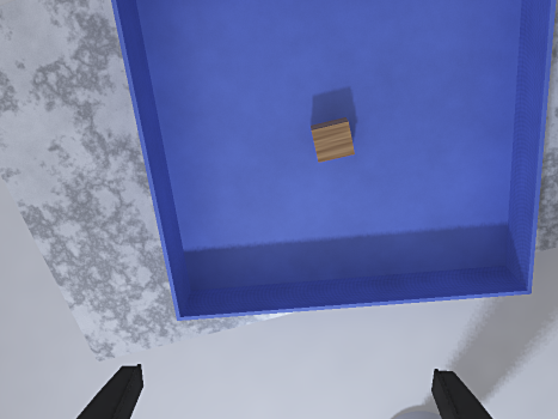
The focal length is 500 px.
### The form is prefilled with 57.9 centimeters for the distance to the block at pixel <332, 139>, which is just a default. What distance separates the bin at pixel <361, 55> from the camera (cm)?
42.8 cm

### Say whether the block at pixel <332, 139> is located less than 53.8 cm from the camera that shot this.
yes

